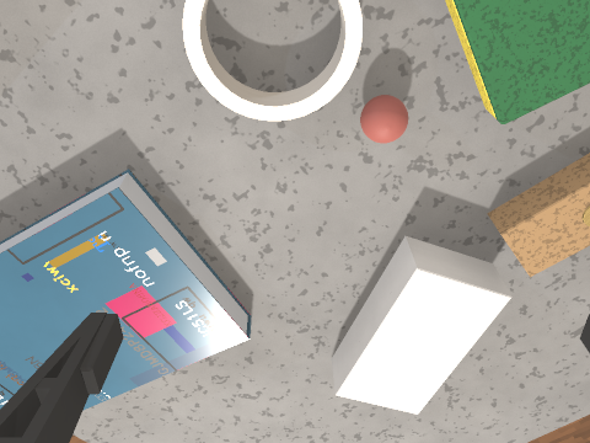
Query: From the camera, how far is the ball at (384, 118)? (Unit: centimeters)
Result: 28.4 centimetres.
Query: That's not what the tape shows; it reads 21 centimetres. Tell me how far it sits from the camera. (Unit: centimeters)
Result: 21 centimetres.
